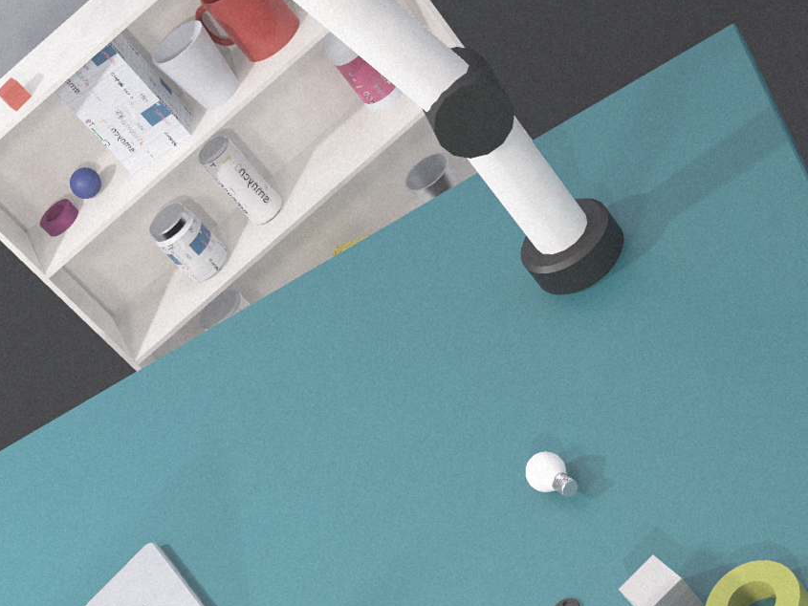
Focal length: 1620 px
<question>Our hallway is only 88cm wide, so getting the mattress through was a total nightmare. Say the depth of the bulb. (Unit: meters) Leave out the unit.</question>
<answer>1.158</answer>
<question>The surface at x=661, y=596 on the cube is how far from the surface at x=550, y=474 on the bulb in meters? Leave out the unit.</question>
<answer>0.166</answer>
